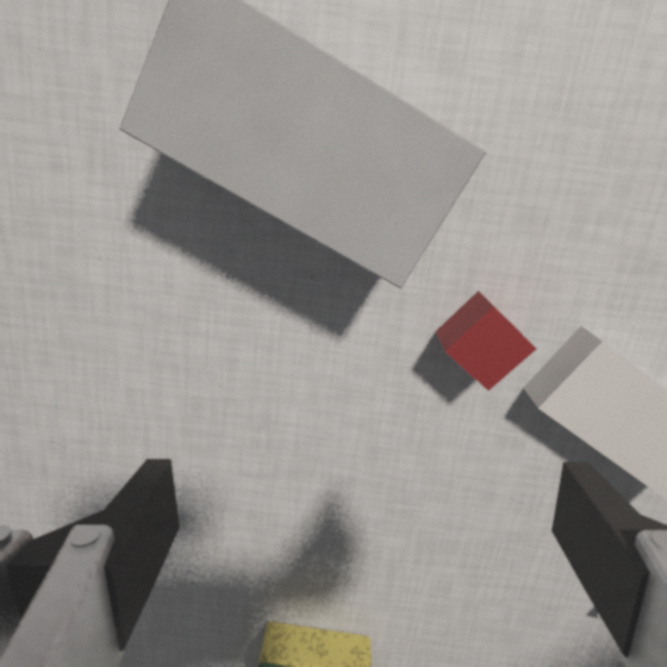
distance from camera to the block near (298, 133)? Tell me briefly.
The range from the camera to the block near (298, 133) is 16.5 cm.
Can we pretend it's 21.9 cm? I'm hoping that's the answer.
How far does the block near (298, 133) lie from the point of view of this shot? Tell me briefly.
The z-distance from the camera to the block near (298, 133) is 16.5 cm.
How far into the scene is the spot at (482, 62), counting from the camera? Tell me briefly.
The spot at (482, 62) has a depth from the camera of 20.4 cm.
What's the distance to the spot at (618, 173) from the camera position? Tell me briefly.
The spot at (618, 173) sits 21.5 cm from the camera.
